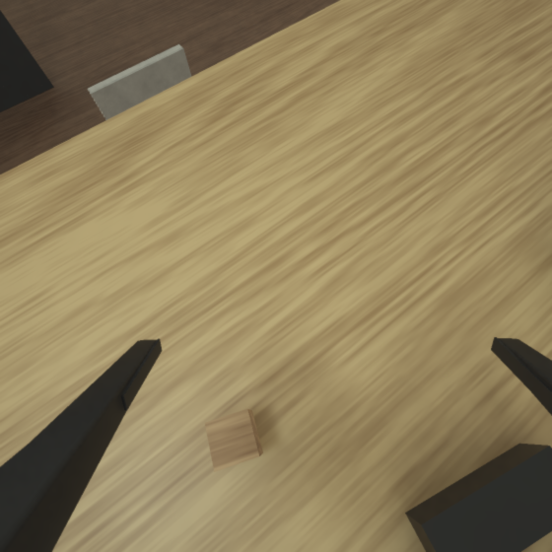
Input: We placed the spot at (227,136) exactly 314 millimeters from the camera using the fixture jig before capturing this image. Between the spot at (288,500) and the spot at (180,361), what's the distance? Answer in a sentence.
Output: The distance from the spot at (288,500) to the spot at (180,361) is 108 millimeters.
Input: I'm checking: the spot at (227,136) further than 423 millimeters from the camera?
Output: no
